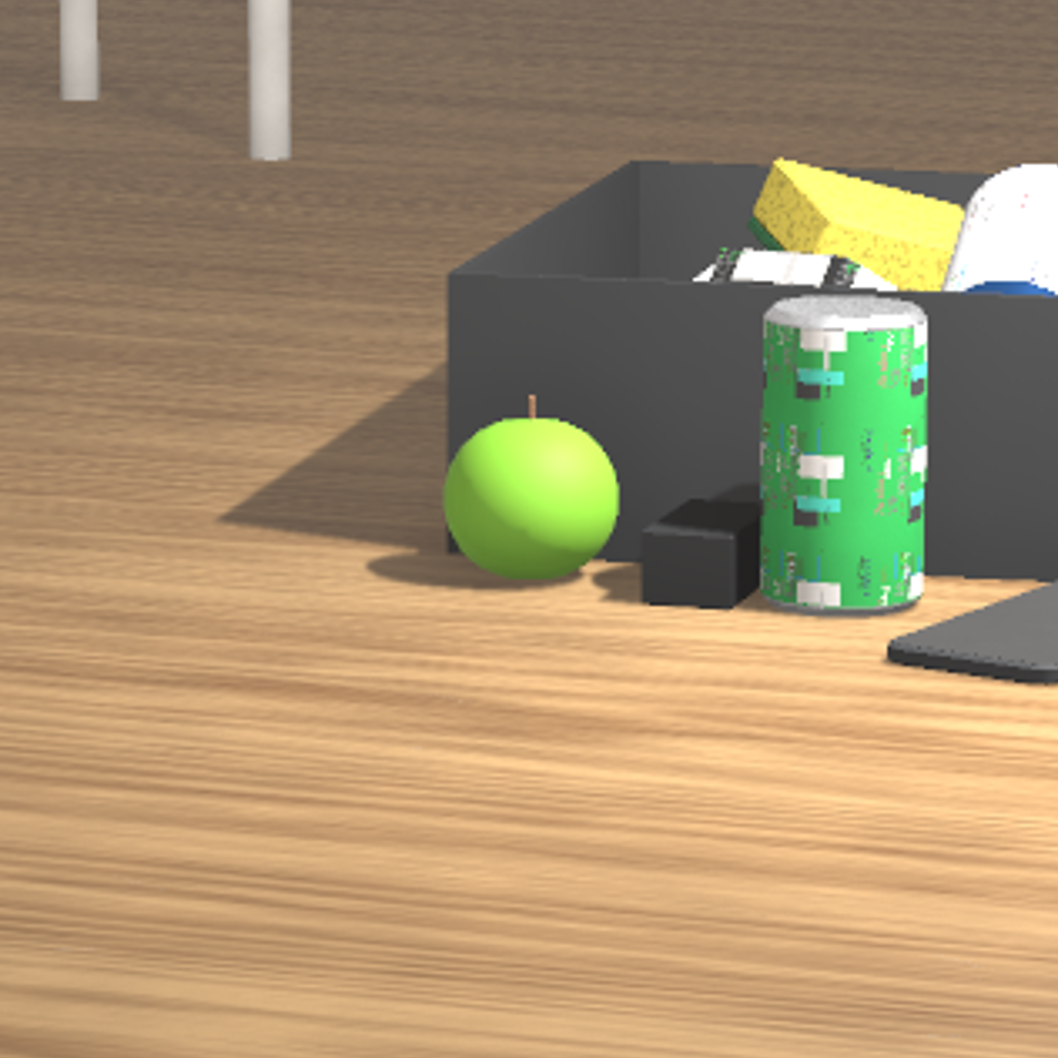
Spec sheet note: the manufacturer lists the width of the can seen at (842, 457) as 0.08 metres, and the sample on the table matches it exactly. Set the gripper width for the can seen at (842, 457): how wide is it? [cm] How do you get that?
Physical span ≈ 8.0 cm (as stated)
So the width is 8.0 cm.
